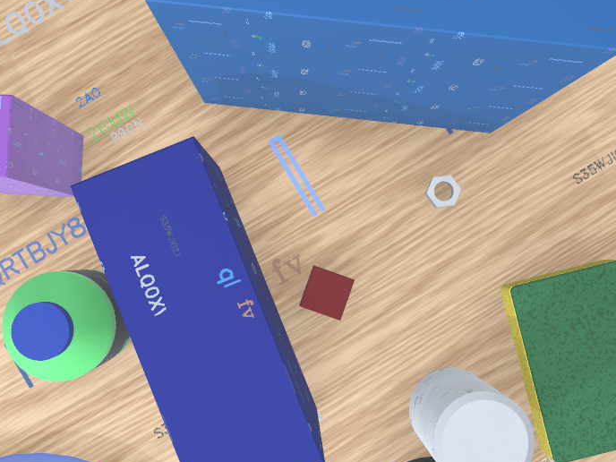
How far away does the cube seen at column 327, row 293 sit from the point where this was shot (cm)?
71 centimeters
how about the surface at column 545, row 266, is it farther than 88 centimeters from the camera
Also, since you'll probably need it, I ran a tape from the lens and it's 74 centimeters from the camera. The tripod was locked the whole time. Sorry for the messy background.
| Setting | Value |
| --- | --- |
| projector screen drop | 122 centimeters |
no
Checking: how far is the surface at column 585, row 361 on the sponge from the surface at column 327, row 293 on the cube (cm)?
16 centimeters
